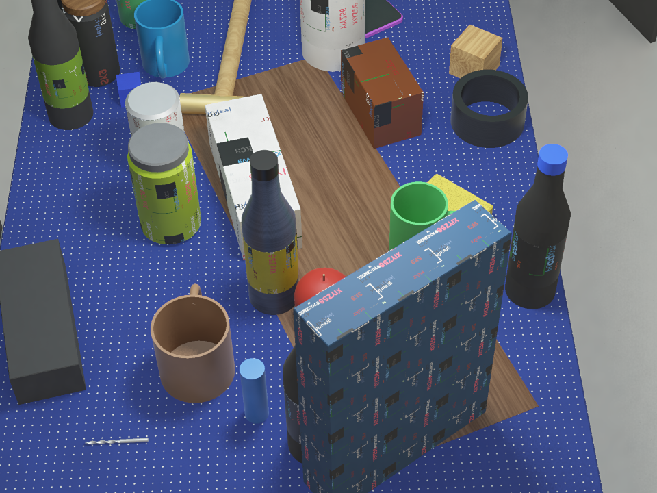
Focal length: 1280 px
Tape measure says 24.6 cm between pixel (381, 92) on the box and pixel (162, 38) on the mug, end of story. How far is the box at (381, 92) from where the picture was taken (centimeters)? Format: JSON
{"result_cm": 128.6}
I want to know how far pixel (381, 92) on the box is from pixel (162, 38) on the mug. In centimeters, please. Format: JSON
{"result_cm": 24.6}
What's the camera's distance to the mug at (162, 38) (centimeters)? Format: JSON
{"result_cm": 135}
